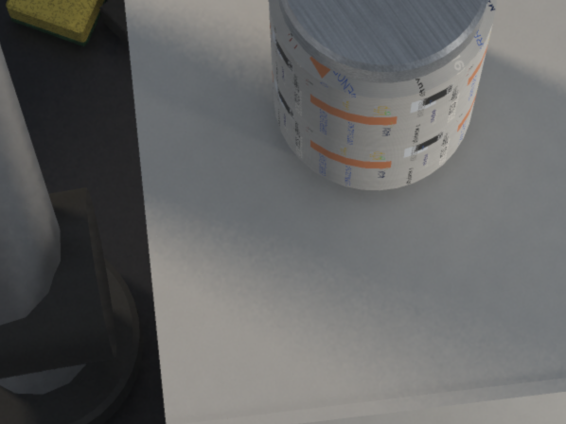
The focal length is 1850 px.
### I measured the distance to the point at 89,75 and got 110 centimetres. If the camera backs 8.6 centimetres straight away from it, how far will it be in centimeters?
118.6

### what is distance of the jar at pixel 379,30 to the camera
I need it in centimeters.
58.6

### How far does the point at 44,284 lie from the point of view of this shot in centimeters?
88.1

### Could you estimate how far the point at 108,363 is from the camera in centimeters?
101.7

